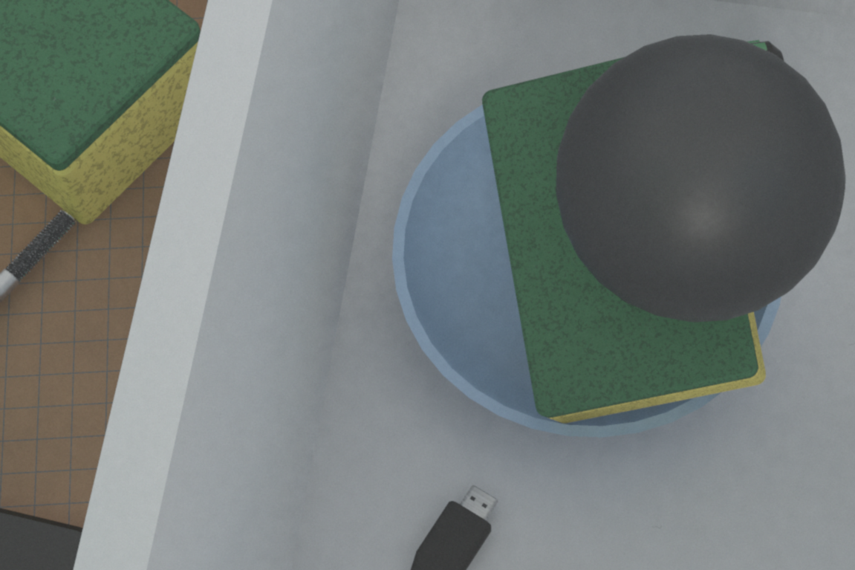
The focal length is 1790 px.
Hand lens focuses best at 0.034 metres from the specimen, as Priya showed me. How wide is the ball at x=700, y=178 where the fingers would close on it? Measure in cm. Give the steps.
Distance from the camera ≈ 39.7 cm
Opposite edges: (568, 119), (831, 236)
Size in pixels = √((831 - 568)² + (236 - 119)²) = 288 px
Physical size = distance from the camera · size in pixels / focal length = 39.7 · 288 / 1790 = 6.4 cm
